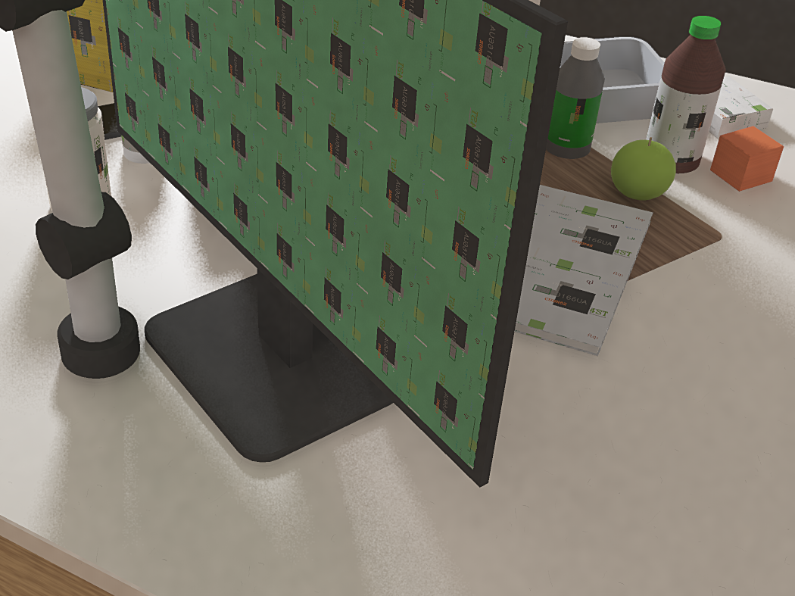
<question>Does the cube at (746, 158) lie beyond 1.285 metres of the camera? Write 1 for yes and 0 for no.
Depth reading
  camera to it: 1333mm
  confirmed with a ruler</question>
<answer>1</answer>
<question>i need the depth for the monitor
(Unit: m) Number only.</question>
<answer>0.881</answer>
